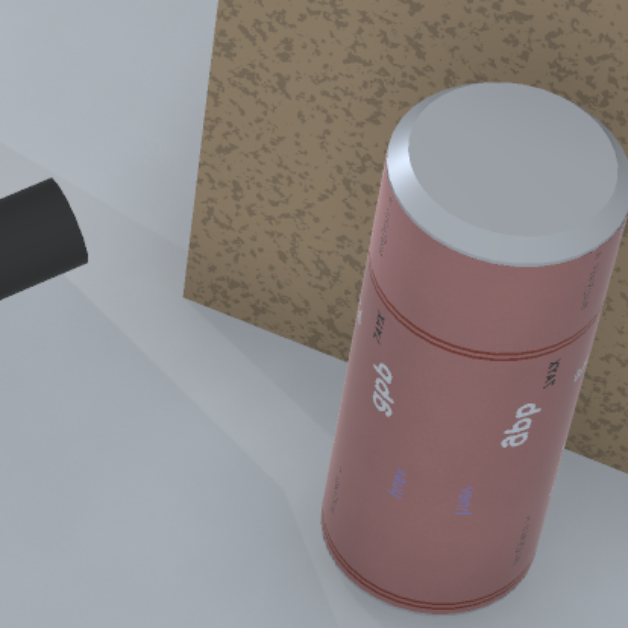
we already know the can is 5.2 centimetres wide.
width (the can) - 5.2 centimetres.
